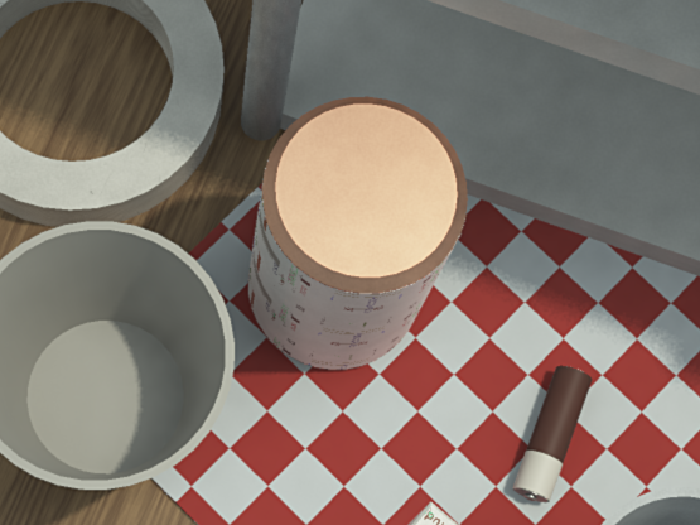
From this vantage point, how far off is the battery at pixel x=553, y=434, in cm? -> 66.1 centimetres
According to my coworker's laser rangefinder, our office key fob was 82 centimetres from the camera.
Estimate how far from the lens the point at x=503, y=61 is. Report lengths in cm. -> 69.7 centimetres
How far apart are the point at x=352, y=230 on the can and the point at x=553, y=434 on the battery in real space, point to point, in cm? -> 14.4 centimetres
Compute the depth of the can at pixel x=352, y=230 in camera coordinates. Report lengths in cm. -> 56.2 centimetres
